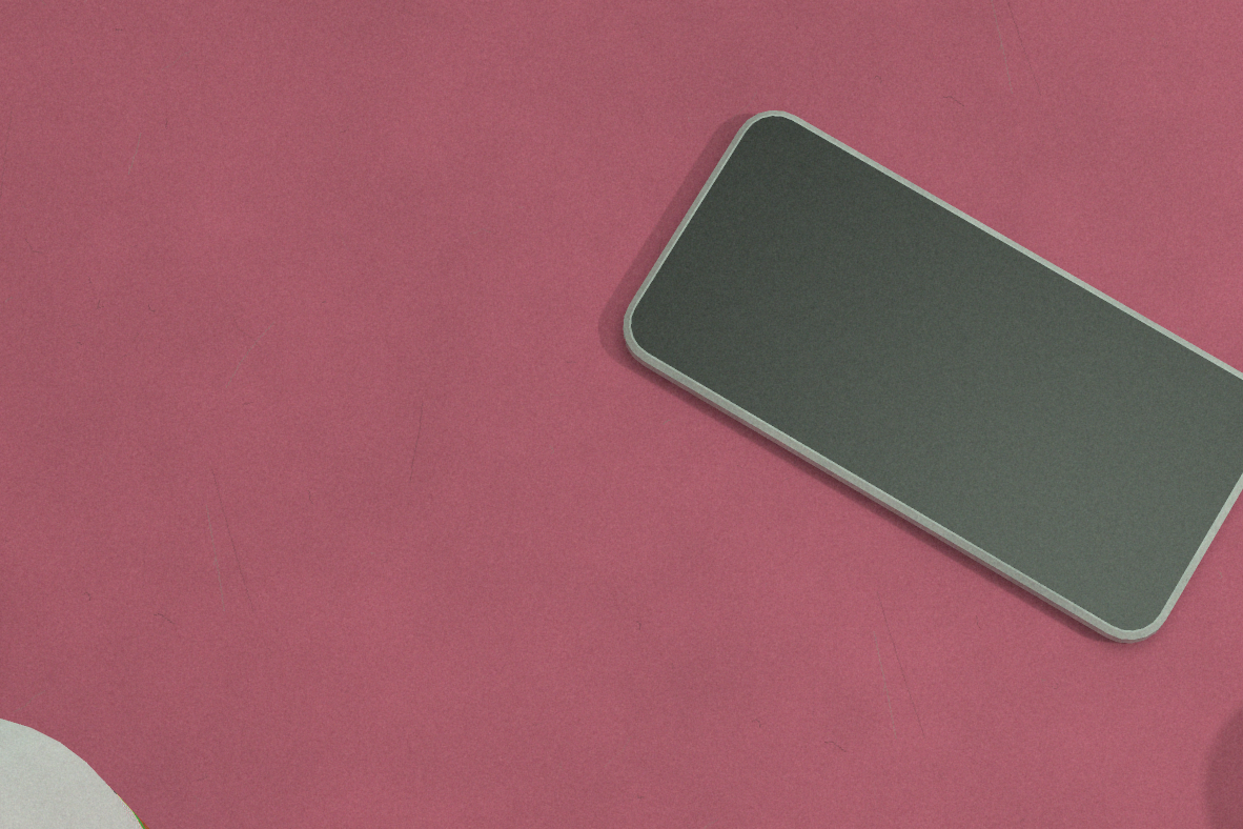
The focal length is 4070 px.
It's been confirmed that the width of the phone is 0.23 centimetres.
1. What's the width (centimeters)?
I think there's been a mix-up: it looks like 7.5 centimetres, not 0.23 centimetres.
